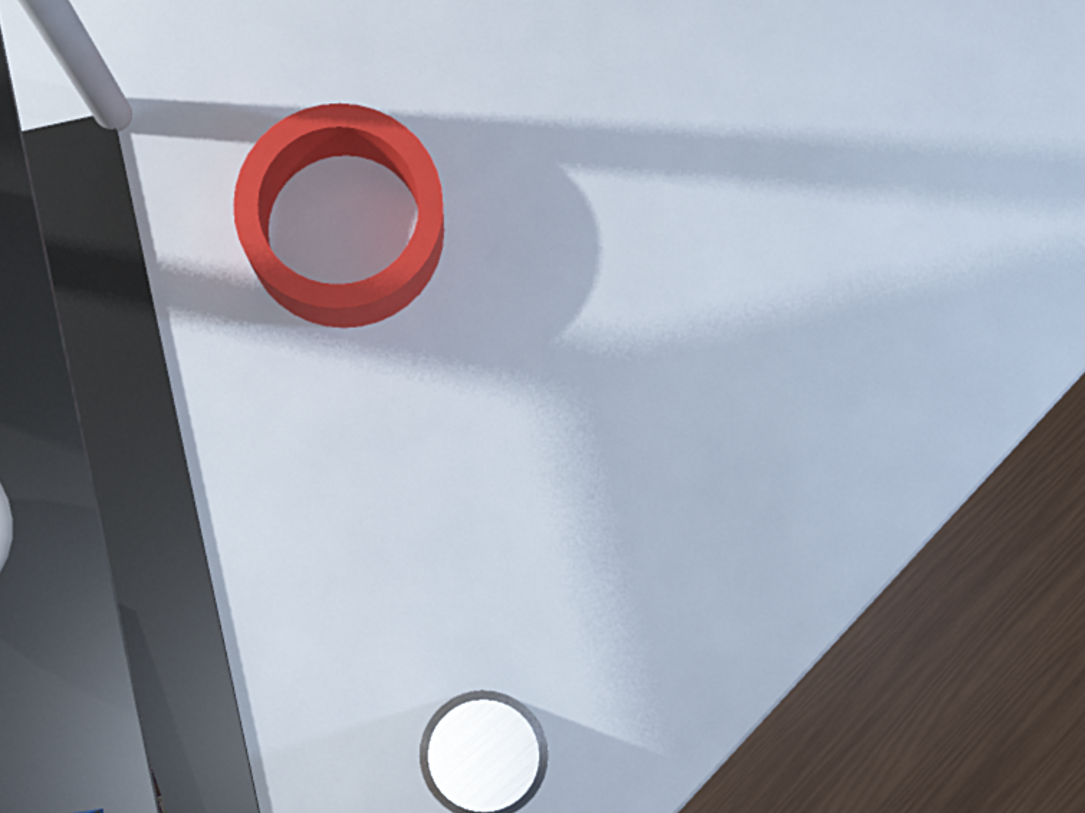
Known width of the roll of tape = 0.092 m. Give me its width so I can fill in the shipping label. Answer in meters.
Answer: 0.092 m.
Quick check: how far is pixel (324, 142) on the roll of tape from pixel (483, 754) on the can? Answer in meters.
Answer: 0.299 m.
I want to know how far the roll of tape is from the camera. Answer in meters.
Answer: 0.83 m.
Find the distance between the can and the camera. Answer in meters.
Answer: 0.698 m.
